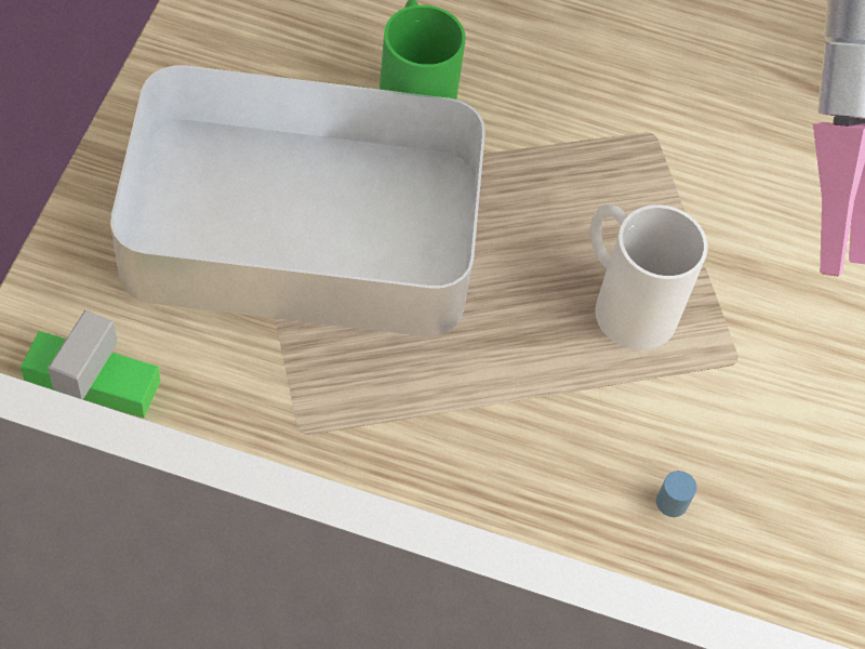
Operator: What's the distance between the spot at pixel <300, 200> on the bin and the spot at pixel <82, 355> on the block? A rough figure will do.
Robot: 0.3 metres
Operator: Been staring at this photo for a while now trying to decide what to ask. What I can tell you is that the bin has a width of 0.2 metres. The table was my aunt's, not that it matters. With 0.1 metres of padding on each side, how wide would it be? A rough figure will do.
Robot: 0.4 metres
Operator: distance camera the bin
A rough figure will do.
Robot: 1.3 metres
